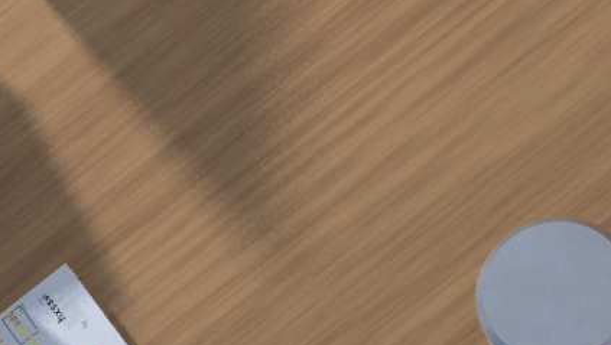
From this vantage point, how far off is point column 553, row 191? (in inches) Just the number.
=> 46.1
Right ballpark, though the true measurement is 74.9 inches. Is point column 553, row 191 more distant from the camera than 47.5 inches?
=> Yes
